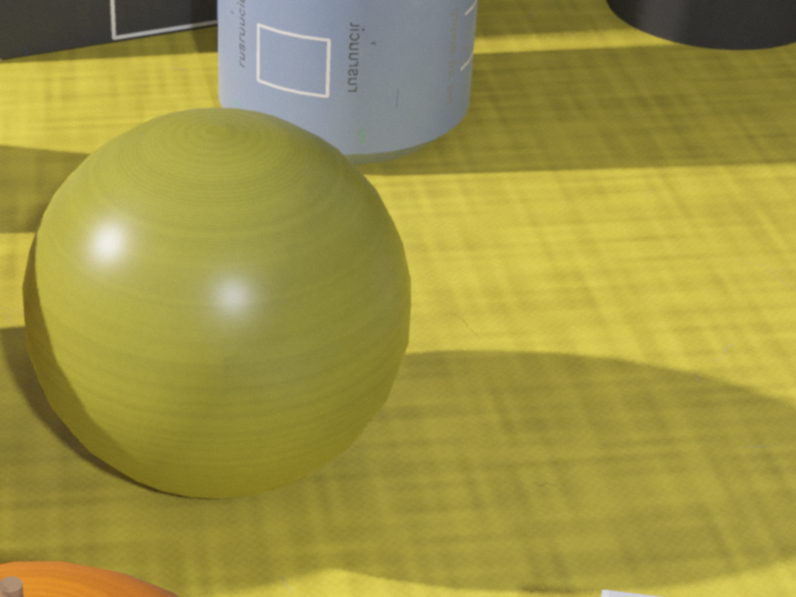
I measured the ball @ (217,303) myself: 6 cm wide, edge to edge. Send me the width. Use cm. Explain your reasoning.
True size ≈ 6.0 cm, as given
Answer: 6.0 cm
